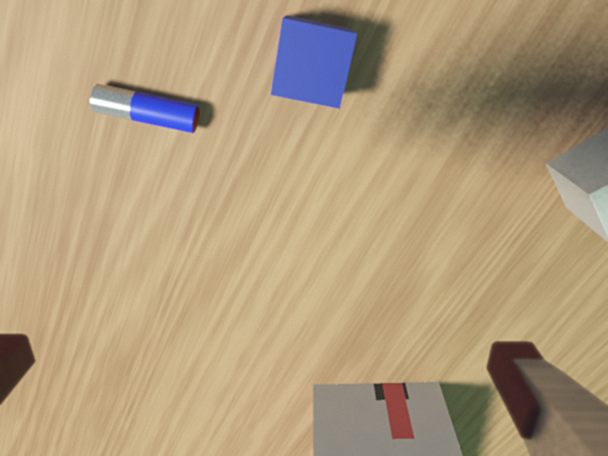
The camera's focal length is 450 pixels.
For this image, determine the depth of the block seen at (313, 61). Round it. 0.19 metres.
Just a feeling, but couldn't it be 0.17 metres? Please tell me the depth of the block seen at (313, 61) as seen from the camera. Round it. 0.19 metres.
